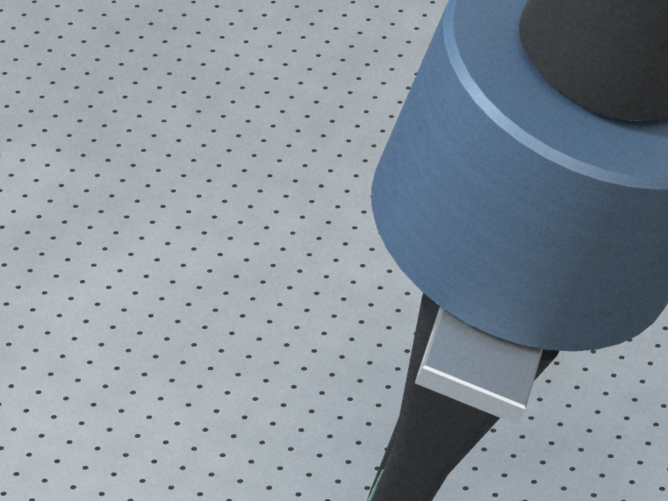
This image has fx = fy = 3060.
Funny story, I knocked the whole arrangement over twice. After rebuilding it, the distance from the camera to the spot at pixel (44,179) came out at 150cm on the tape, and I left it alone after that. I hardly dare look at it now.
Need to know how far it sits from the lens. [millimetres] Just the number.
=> 1500
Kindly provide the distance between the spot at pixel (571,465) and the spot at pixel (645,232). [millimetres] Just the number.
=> 699
